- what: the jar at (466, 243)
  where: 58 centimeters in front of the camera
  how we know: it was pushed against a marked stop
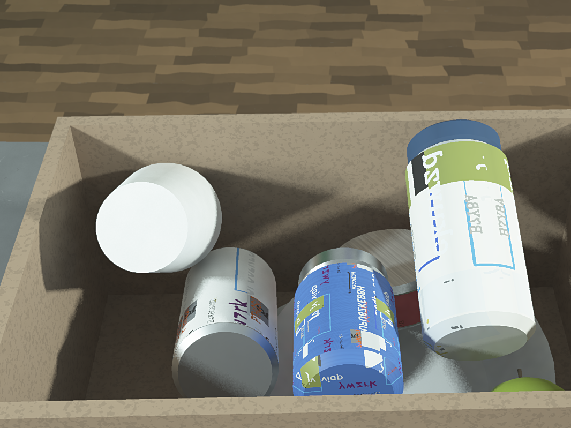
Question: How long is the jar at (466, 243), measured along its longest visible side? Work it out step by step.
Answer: Depth ≈ 58.0 cm, as given
Edge pixels: (443, 121), (483, 359)
Size in pixels = √((483 − 443)² + (359 − 121)²) = 241 px
Focal length ≈ 970 px
True size = depth × size in pixels / focal length = 58.0 × 241 / 970 = 14.4 cm
